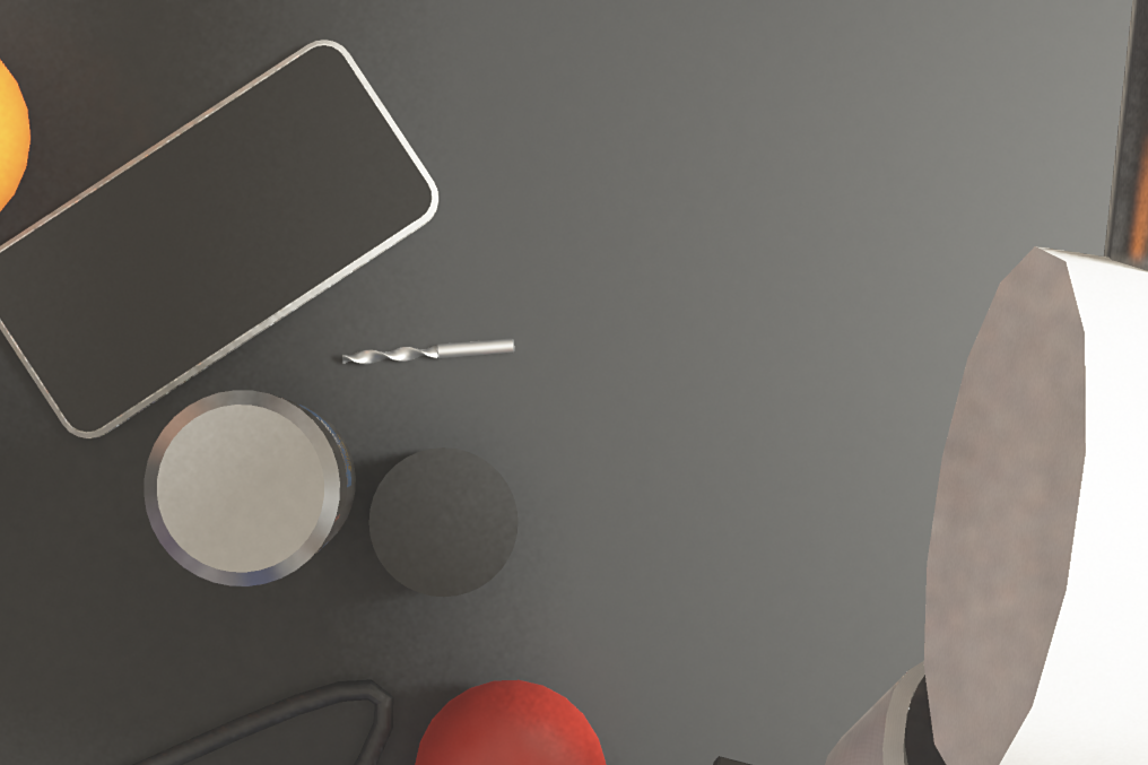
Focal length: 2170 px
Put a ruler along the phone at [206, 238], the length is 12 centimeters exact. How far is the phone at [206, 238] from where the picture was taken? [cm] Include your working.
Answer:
Real size ~ 12.0 cm (from the question)
Edge pixels: (22, 360), (391, 118)
Apparent size = sqrt((391 - 22)**2 + (360 - 118)**2) = 441 px
Depth = focal length * real size / apparent size = 2170 * 12.0 / 441 = 59.0 cm
